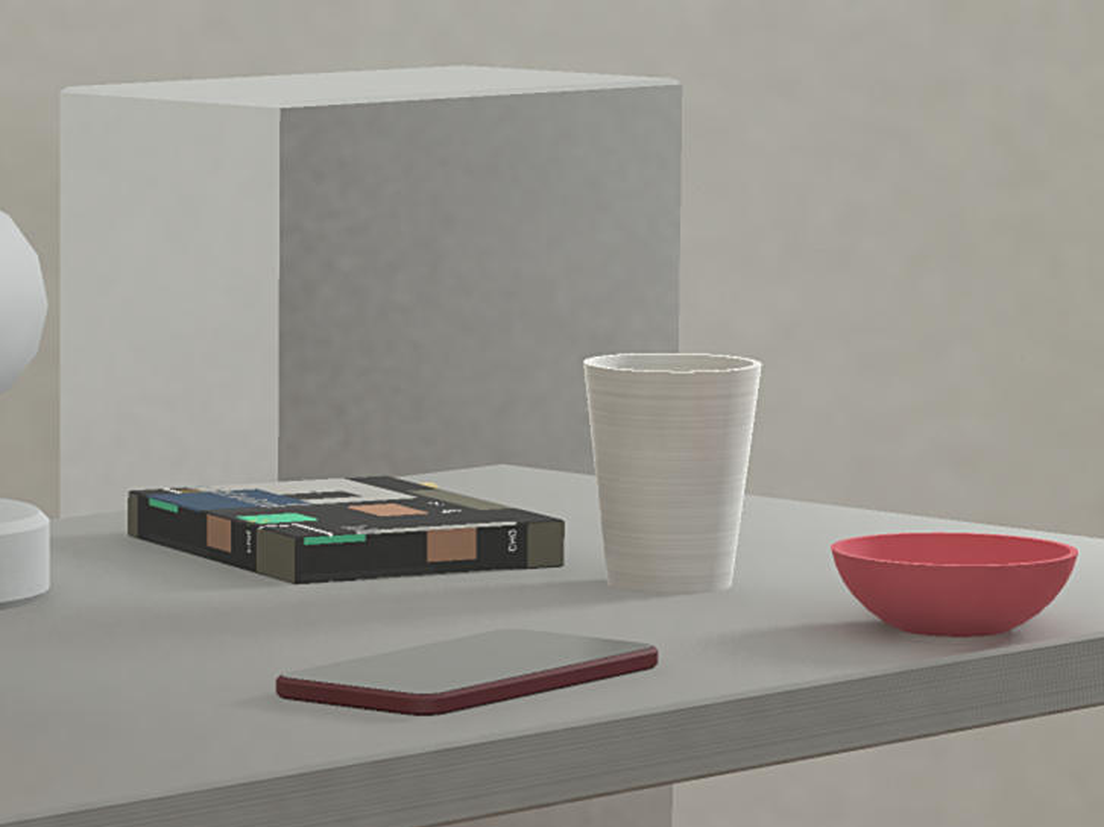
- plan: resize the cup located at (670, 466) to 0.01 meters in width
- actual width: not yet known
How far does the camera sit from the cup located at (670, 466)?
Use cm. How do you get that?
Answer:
True size: about 6.1 cm
Edges: (596, 473), (746, 473)
Size in pixels = 746 - 596 = 150 px
Focal length: about 6050 px
Depth = focal length * true size / size in pixels = 6050 * 6.1 / 150 = 246.0 cm
